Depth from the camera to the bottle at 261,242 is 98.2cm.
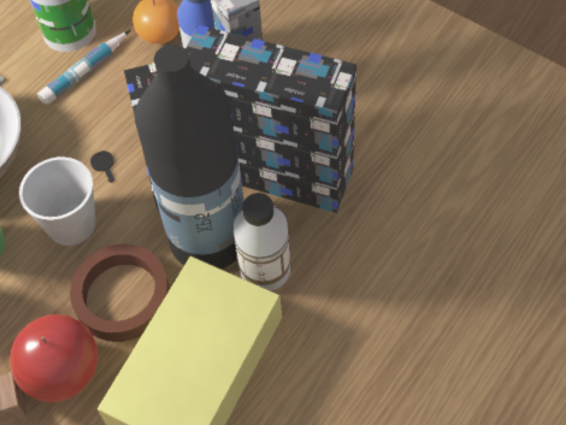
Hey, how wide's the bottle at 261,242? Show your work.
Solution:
Distance = 98.2 cm (your figure)
Edges: (236, 244), (287, 239)
Apparent span = √((287 − 236)² + (244 − 239)²) = 51 px
Focal length ≈ 1000 px
Real span = distance × apparent span / focal length = 98.2 × 51 / 1000 = 5.0 cm
